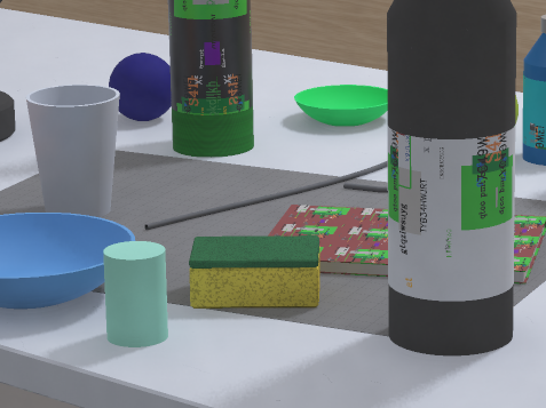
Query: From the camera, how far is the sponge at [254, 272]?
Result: 1.68 meters
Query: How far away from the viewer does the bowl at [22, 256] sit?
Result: 1.78 meters
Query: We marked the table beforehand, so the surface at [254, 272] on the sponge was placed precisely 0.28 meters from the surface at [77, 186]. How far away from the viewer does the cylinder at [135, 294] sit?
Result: 1.63 meters
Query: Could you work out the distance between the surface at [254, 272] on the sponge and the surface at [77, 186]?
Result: 0.28 meters
